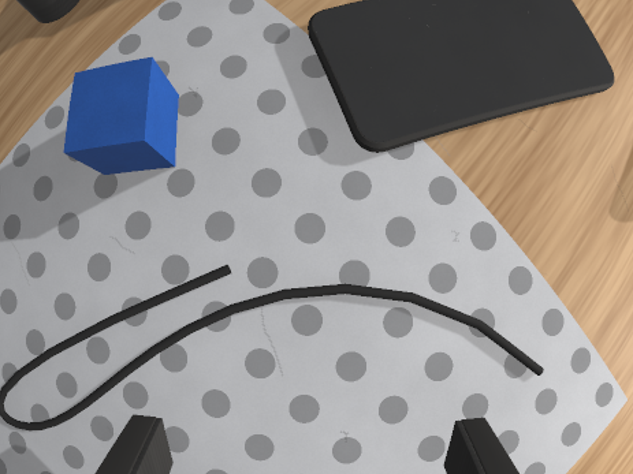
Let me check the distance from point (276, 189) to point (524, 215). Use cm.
10.2

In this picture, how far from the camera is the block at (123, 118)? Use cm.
12.6

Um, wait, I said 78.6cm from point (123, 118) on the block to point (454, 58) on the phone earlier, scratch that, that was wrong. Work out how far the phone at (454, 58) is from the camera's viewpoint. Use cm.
15.6

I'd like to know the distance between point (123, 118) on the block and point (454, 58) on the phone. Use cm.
13.1

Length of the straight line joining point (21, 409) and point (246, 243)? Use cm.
13.4

